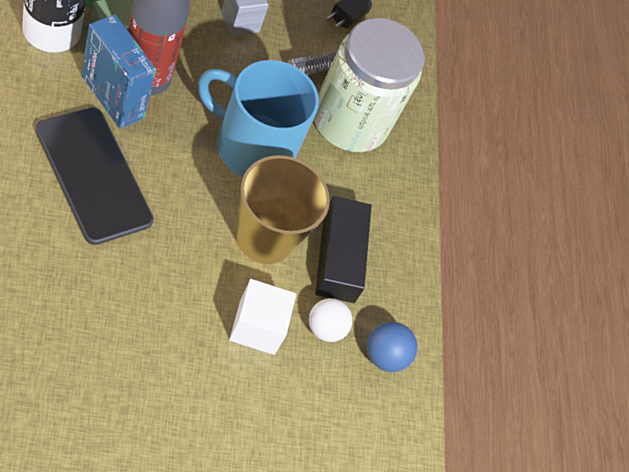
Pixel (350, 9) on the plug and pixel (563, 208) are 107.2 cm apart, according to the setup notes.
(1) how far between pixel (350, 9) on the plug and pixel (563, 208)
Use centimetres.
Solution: 107.2 cm.
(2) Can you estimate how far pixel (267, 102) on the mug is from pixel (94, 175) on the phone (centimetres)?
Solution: 19.3 cm.
